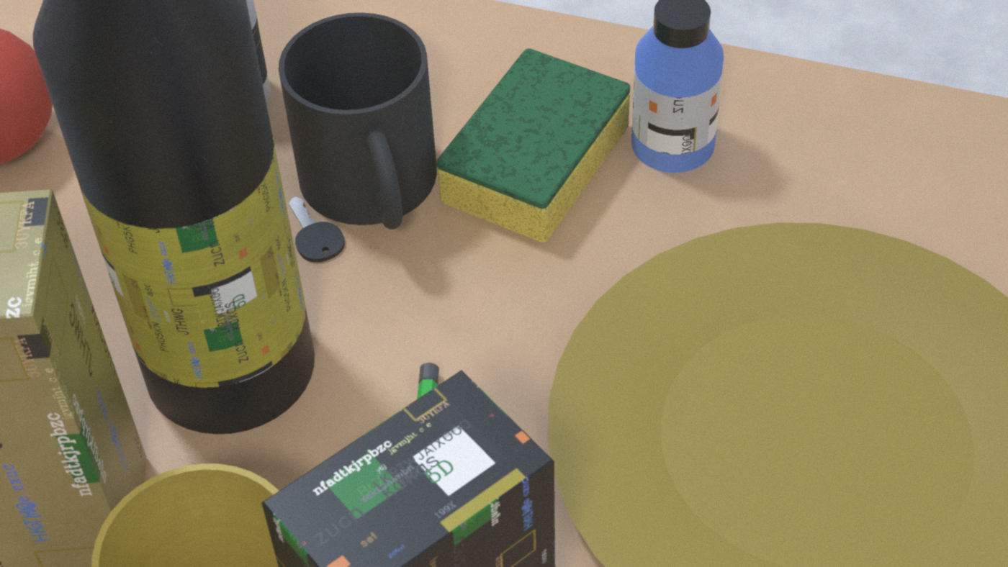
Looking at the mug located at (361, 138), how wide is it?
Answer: 7.7 cm
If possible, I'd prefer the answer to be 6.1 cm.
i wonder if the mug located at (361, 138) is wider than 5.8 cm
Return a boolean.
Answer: True
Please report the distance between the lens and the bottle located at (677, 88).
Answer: 87.8 cm
